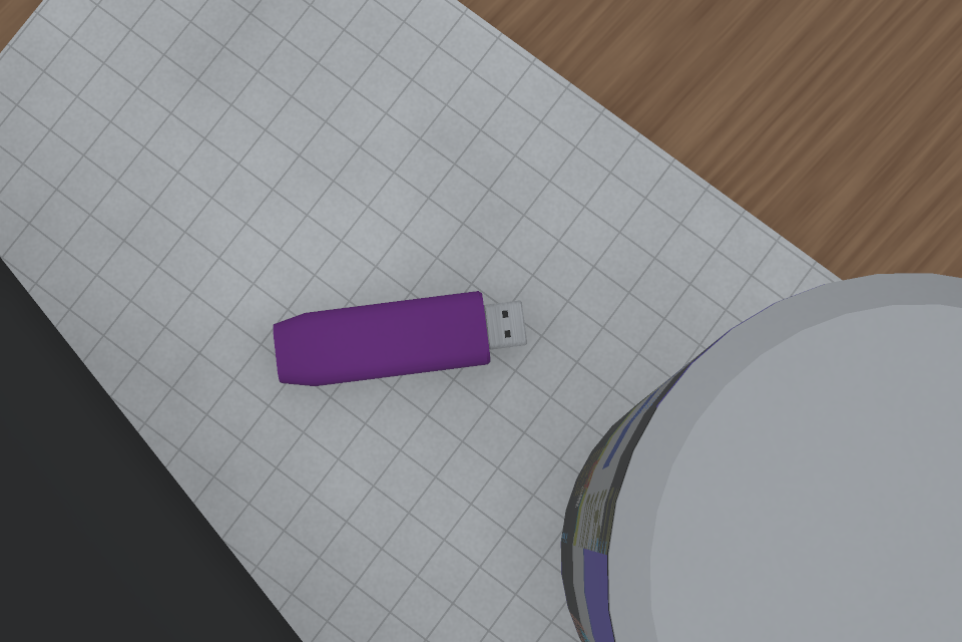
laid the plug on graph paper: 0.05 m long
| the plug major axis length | 0.05 m |
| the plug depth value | 0.31 m |
